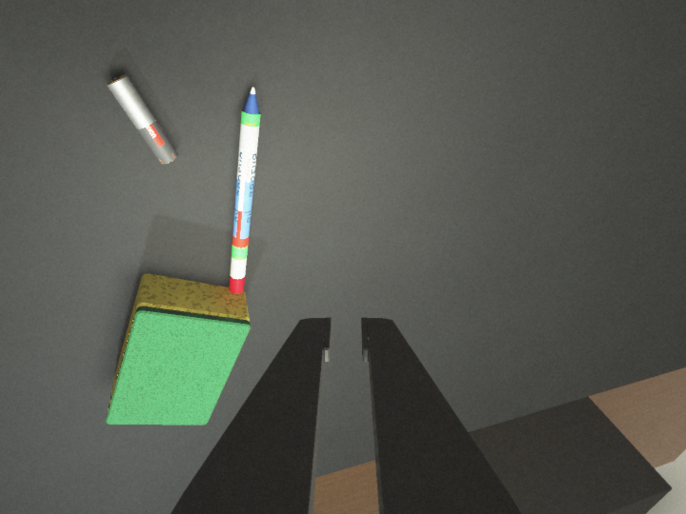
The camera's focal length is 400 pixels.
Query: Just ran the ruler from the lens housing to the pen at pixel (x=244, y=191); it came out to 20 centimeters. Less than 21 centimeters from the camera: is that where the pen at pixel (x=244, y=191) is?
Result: Yes.
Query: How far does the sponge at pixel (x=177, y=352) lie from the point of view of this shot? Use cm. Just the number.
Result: 22
